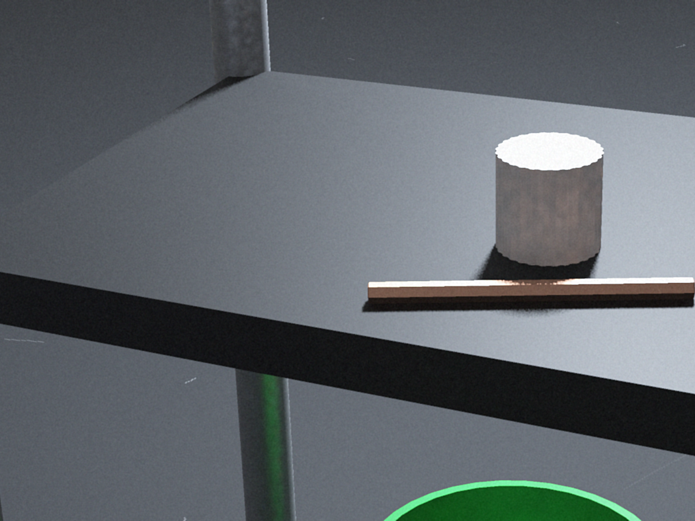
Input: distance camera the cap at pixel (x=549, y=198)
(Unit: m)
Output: 0.404 m
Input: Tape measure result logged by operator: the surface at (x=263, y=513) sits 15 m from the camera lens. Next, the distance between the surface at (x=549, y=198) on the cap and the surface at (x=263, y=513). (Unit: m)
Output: 0.261 m
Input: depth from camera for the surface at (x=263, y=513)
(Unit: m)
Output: That 15 m doesn't fit this picture. I'd estimate 0.628 m.
